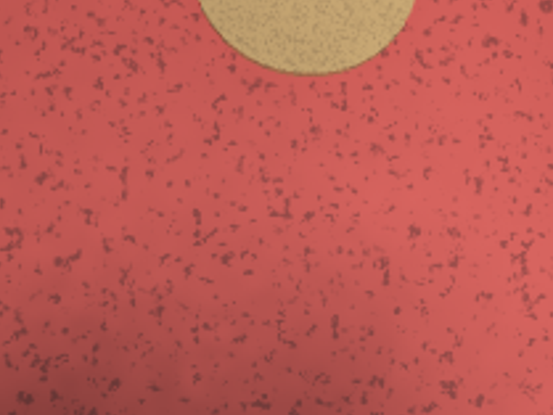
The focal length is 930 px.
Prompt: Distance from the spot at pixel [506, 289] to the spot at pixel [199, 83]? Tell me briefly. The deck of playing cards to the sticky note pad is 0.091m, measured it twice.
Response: Straight-line distance, the spot at pixel [199, 83] to the spot at pixel [506, 289]: 0.137m.

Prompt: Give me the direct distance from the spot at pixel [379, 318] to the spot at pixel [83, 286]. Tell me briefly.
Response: Going straight from the spot at pixel [379, 318] to the spot at pixel [83, 286] covers 0.106m.

